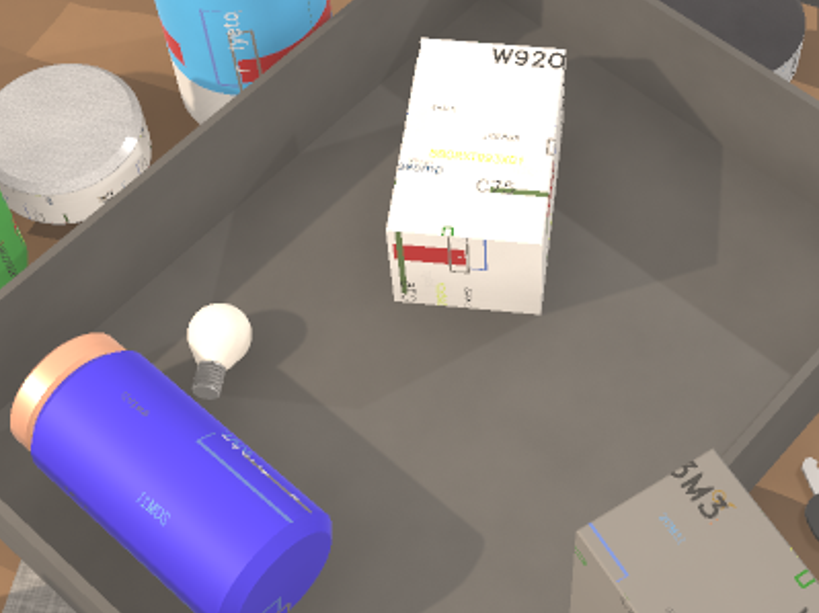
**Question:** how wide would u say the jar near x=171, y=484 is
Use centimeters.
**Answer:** 6.4 cm

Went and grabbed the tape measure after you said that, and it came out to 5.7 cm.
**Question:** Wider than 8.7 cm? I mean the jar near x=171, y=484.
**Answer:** no

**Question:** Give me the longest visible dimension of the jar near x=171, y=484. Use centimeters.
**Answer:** 13.8 cm

